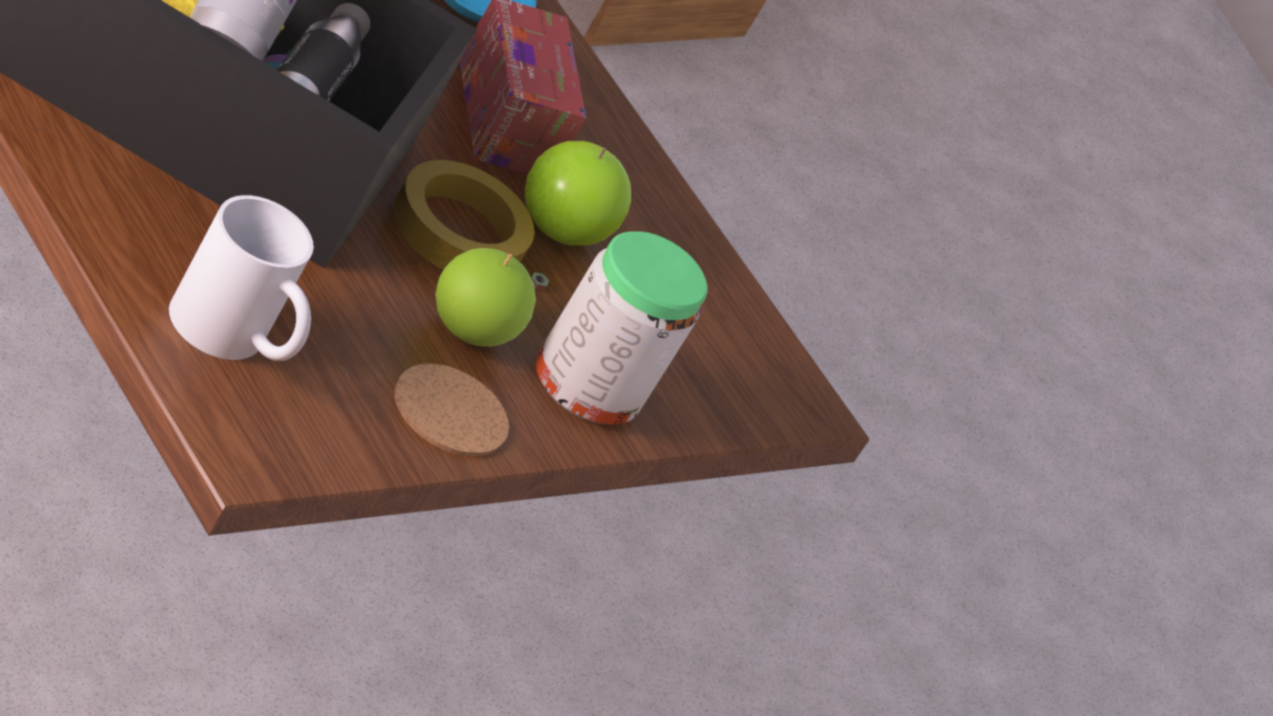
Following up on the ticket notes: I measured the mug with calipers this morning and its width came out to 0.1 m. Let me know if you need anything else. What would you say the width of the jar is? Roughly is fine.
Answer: 0.1 m
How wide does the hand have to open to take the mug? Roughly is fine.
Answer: 0.1 m
